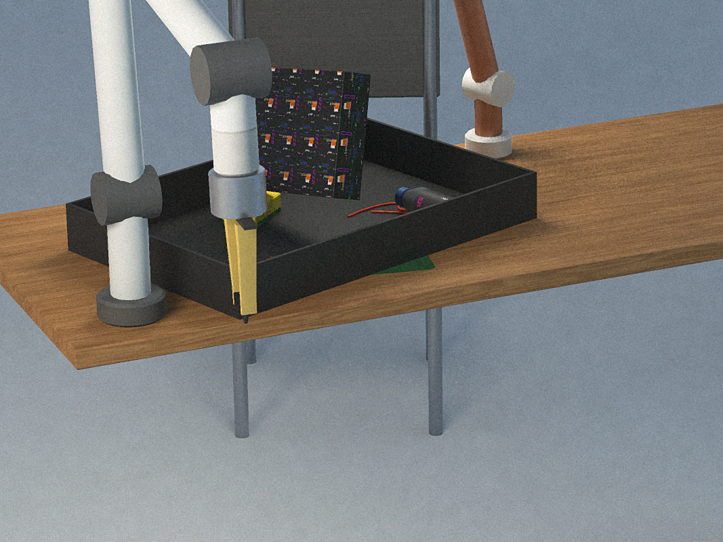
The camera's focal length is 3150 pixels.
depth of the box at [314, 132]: 4.7 m
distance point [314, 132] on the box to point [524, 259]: 0.4 m
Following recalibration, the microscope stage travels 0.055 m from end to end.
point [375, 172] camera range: 5 m
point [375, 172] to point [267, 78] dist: 1.2 m
